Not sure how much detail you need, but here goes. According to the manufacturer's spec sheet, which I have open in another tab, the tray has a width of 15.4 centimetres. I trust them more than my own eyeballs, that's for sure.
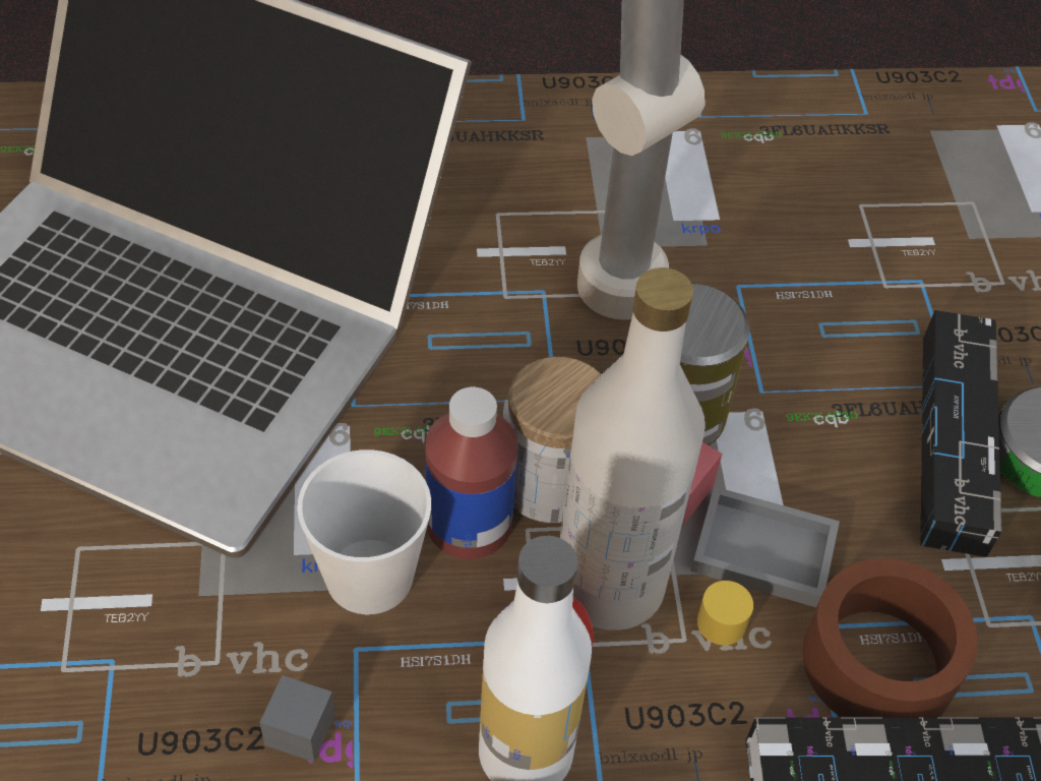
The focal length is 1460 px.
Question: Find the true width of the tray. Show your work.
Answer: Actual size ≈ 15.4 cm (from the question)
No estimate is needed, so the answer is 15.4 cm.
